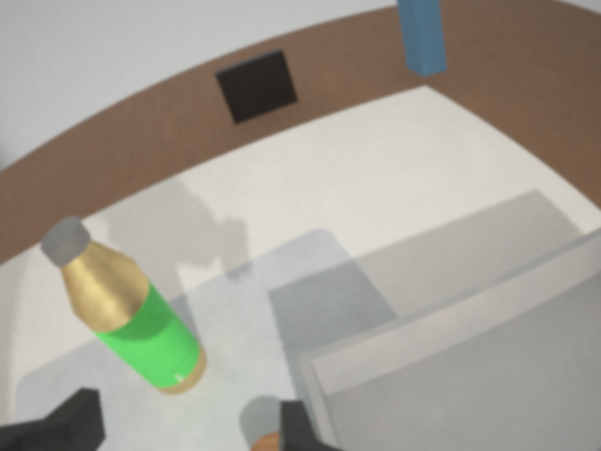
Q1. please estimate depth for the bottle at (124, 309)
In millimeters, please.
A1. around 212 millimeters

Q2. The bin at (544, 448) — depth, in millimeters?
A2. around 177 millimeters

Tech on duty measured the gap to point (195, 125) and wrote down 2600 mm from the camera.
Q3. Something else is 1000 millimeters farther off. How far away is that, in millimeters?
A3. 3600 millimeters

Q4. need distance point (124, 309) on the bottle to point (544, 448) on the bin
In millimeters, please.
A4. around 281 millimeters

